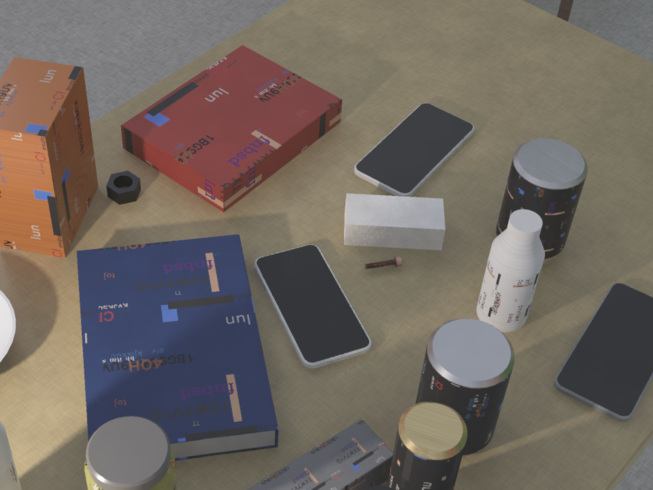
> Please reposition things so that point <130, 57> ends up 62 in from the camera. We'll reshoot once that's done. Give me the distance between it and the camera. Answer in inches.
The distance from the camera to point <130, 57> is 99.5 in.
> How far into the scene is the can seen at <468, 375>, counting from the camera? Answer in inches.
In camera coordinates, the can seen at <468, 375> has a depth of 36.1 in.
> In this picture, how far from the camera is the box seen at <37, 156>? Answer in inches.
The box seen at <37, 156> has a depth from the camera of 40.5 in.
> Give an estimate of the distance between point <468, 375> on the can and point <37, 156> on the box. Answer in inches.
From point <468, 375> on the can to point <37, 156> on the box it is 17.5 in.
